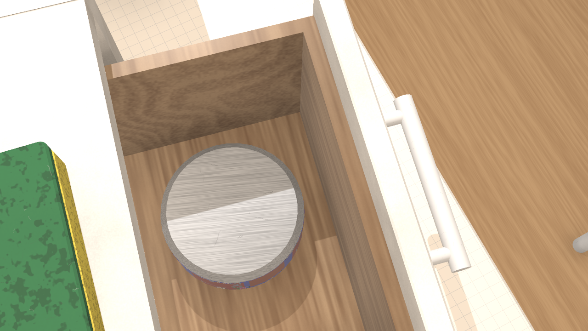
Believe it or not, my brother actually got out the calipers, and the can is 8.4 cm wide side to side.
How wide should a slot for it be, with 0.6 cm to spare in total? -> 9 cm
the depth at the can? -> Approx. 42.8 cm
